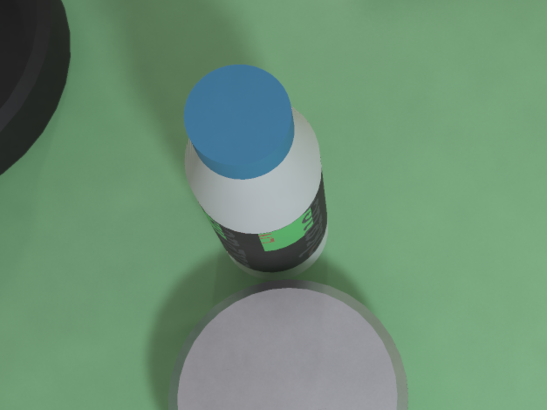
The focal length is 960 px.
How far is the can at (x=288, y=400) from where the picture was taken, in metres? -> 0.337 meters
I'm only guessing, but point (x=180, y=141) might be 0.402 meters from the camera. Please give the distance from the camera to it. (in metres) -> 0.404 meters
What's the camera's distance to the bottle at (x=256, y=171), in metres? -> 0.274 meters
